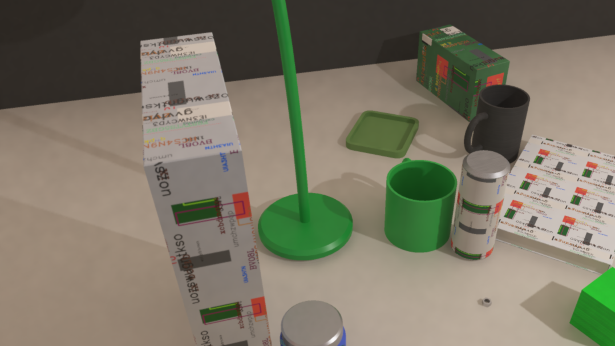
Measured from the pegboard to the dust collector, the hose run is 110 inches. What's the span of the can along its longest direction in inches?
5.4 inches
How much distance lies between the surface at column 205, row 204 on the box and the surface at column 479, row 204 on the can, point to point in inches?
14.5 inches
